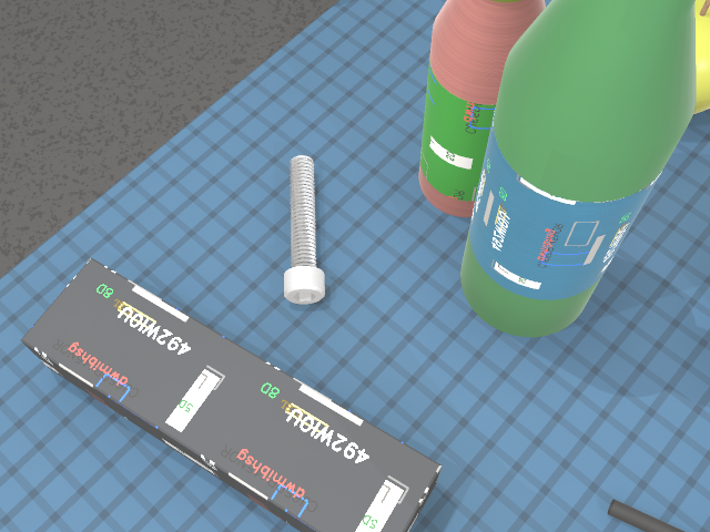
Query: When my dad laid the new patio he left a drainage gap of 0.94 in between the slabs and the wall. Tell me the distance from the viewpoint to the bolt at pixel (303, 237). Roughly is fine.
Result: 15 in
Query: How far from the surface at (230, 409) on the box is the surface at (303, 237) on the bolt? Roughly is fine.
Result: 4 in
